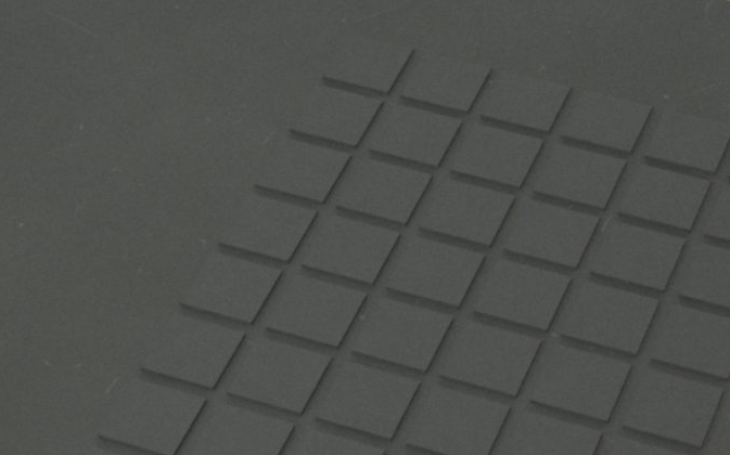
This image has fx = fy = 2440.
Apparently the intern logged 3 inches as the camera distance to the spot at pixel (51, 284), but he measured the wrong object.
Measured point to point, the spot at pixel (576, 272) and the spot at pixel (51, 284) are 4 inches apart.
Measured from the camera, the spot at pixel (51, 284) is 20 inches away.
